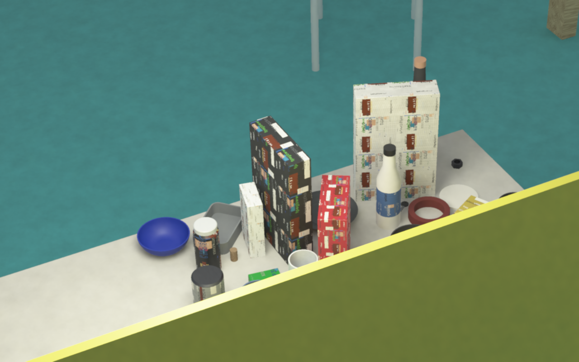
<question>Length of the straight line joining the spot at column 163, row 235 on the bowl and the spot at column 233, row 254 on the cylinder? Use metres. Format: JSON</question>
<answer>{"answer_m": 0.2}</answer>
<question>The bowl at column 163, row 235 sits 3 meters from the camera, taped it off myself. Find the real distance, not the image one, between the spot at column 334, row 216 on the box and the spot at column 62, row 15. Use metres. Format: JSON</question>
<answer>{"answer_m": 2.49}</answer>
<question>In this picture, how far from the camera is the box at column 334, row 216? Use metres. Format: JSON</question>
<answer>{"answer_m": 2.73}</answer>
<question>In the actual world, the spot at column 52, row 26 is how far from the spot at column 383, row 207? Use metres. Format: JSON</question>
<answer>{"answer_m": 2.29}</answer>
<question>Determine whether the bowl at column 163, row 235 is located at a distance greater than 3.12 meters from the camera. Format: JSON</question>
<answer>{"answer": false}</answer>
